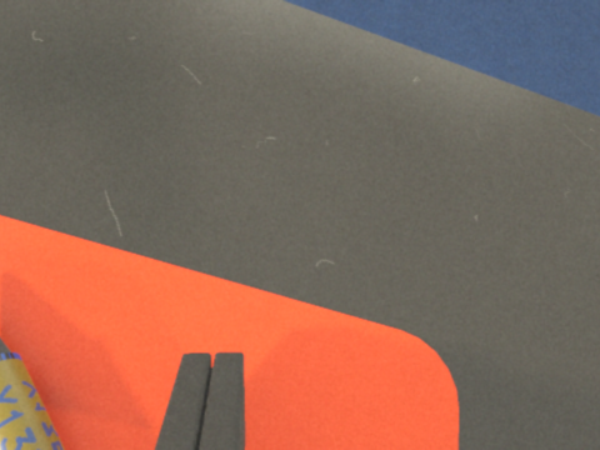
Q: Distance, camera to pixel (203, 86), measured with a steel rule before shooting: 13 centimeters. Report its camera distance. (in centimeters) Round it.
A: 13 centimeters
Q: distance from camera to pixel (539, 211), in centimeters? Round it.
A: 13 centimeters
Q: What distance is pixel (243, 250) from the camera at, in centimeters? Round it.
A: 10 centimeters
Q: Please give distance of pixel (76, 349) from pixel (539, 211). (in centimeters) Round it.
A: 12 centimeters
